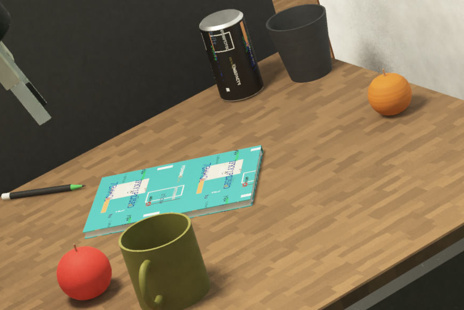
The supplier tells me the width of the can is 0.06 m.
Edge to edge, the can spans 0.06 m.
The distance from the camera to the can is 2.61 m.
